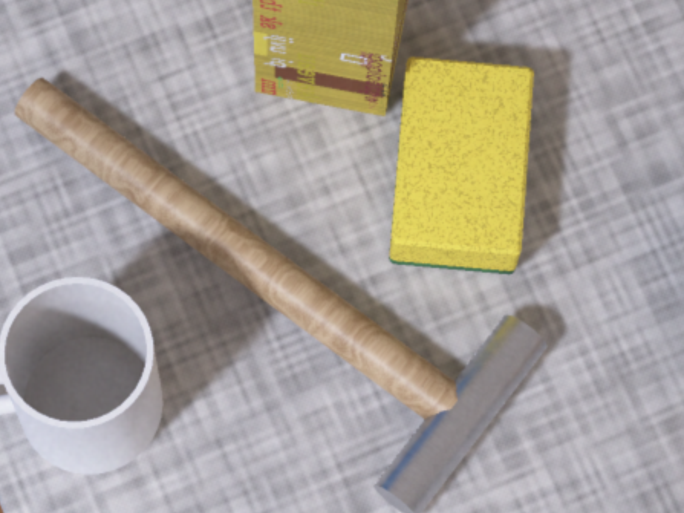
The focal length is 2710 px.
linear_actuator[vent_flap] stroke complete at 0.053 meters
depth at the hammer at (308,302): 1.4 meters
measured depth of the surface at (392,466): 1.3 meters
